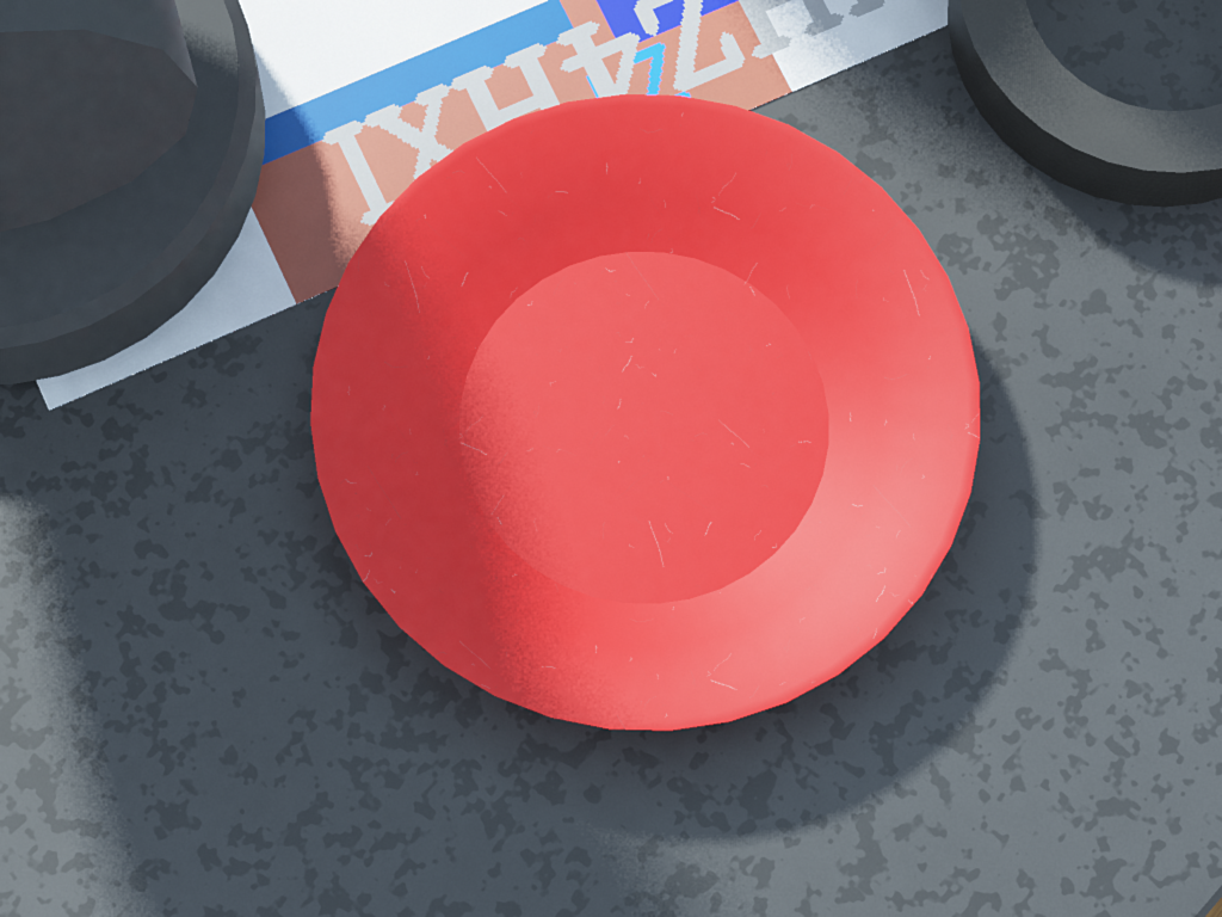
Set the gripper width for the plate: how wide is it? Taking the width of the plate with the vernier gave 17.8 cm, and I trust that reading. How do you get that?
True size = 17.8 cm (your figure)
Answer: 17.8 cm
